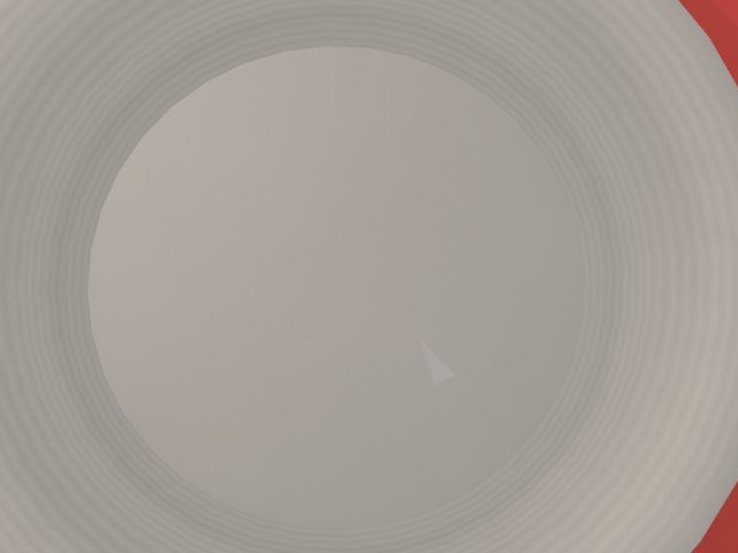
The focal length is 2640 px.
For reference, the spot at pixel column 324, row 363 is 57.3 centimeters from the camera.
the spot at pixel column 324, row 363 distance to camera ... 57.3 centimeters.
